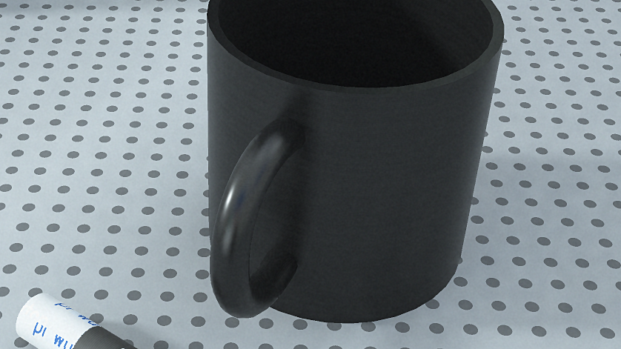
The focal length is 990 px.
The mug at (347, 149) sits 0.256 meters from the camera.
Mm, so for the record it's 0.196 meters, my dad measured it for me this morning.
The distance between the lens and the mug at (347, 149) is 0.196 meters.
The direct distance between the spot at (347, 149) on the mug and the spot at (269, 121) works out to 0.017 meters.
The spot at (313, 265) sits 0.216 meters from the camera.
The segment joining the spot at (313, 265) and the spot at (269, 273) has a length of 0.011 meters.
